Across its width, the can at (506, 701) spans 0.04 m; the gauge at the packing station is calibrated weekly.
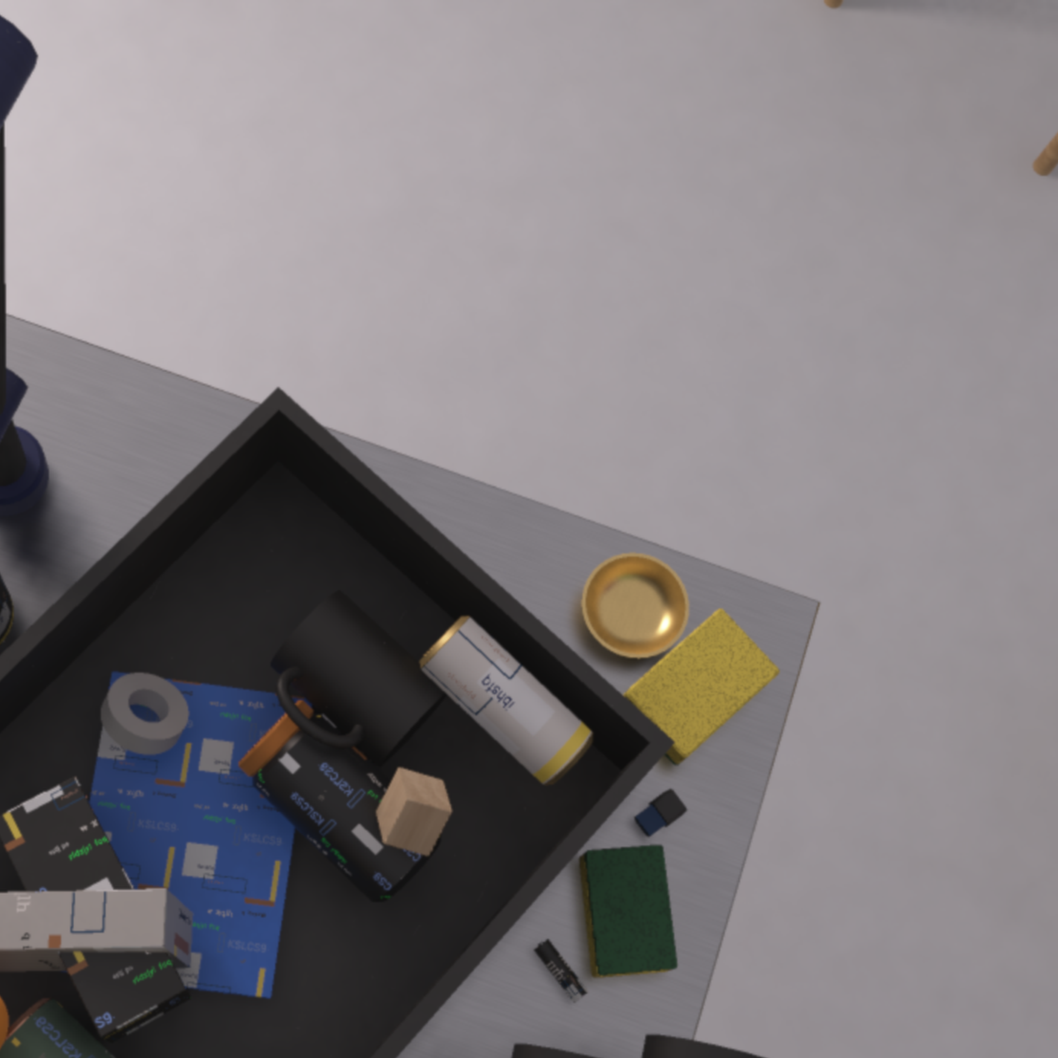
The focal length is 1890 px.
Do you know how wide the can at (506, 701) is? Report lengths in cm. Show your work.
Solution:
Real size = 4.0 cm (as stated)
Answer: 4.0 cm
